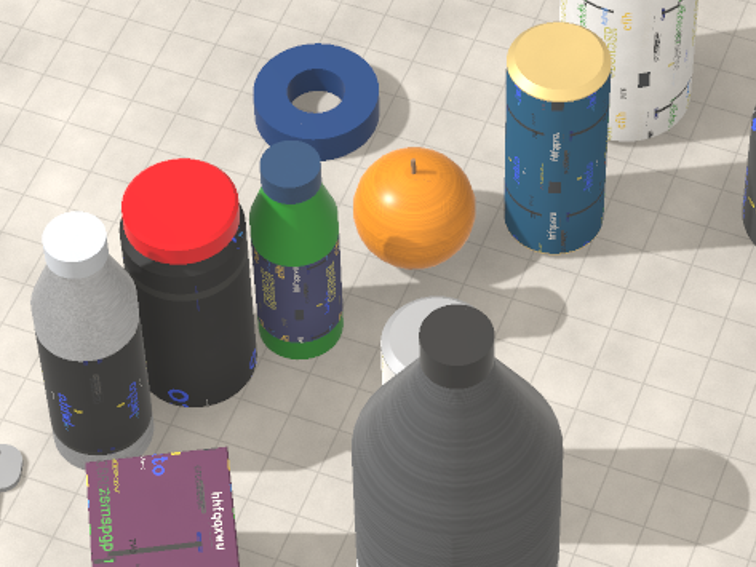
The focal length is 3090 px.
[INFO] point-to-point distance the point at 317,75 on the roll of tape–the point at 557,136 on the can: 0.2 m
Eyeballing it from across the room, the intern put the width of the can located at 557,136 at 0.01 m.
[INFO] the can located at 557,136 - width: 0.05 m
